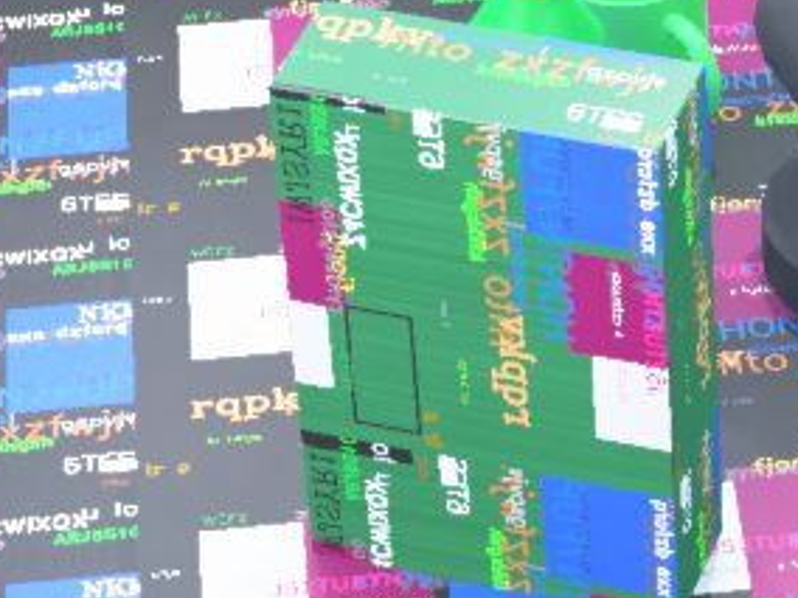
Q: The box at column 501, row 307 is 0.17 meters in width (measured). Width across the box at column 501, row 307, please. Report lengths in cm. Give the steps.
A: Actual span = 17.0 cm (as stated)
Answer: 17.0 cm
